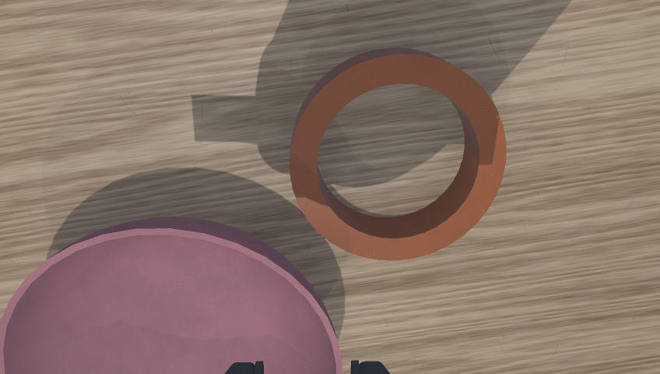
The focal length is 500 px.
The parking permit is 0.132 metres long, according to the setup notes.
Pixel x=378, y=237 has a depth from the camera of 0.246 metres.
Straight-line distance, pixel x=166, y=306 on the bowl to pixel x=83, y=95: 0.121 metres.
